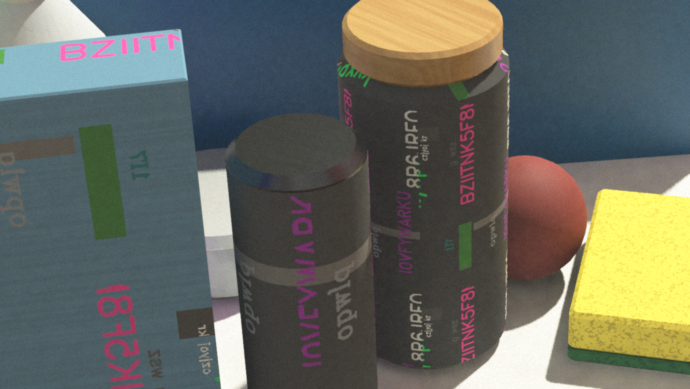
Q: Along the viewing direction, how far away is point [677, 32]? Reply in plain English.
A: The range from the camera to point [677, 32] is 80.3 cm.
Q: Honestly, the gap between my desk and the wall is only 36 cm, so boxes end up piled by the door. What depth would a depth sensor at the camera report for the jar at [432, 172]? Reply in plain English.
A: The range from the camera to the jar at [432, 172] is 64.2 cm.
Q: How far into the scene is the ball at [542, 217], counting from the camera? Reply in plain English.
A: The depth at the ball at [542, 217] is 71.9 cm.
